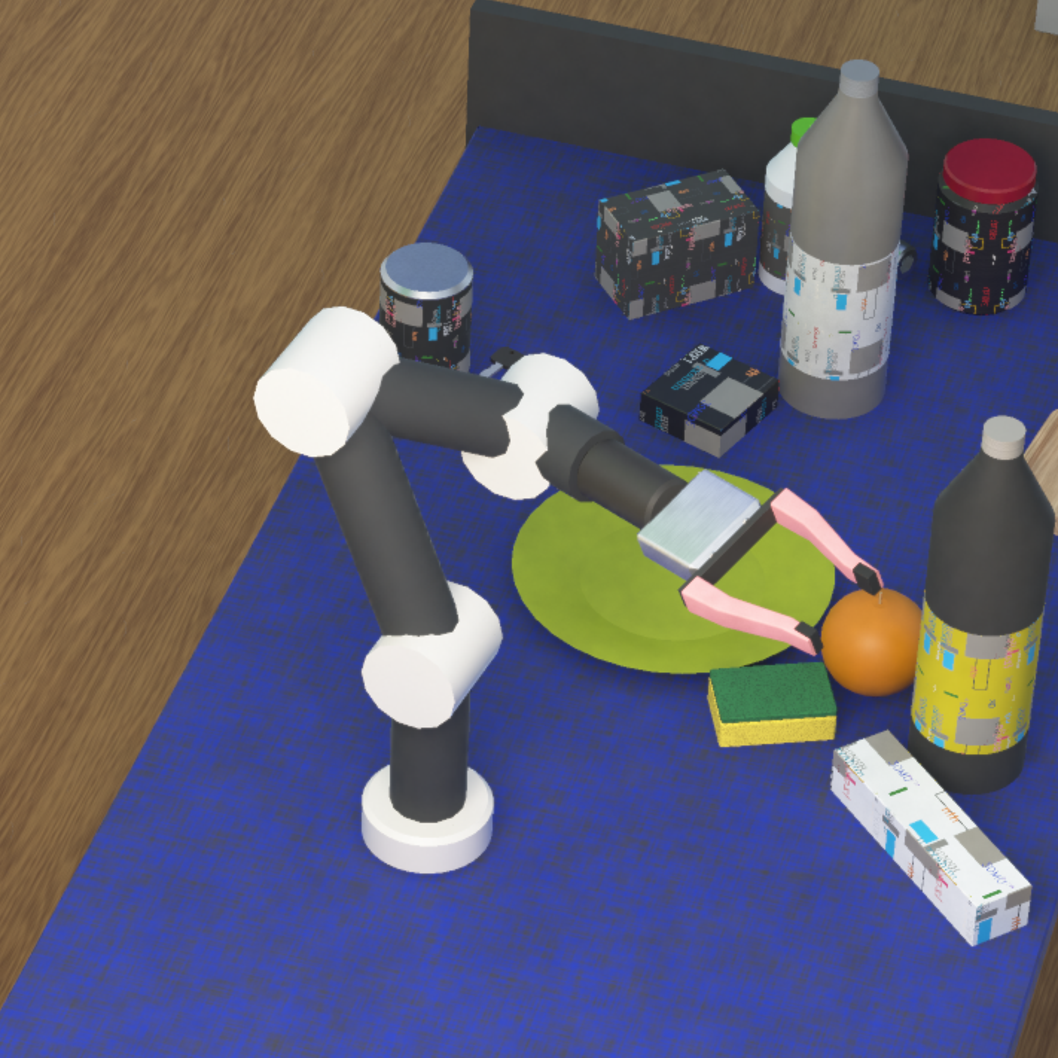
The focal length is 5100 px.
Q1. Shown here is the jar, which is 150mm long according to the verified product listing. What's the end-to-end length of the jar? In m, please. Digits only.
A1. 0.15

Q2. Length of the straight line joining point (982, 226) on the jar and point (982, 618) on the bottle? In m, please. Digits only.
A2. 0.6

